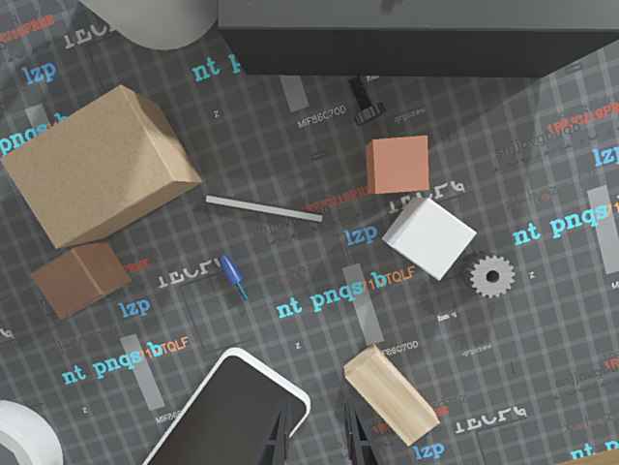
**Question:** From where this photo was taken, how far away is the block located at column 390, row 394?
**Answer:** 22.5 centimeters.

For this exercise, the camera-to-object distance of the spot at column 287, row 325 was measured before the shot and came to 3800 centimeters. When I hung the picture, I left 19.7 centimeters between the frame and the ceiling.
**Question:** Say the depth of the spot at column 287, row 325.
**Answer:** That 3800 centimeters doesn't fit this picture. I'd estimate 23.7 centimeters.

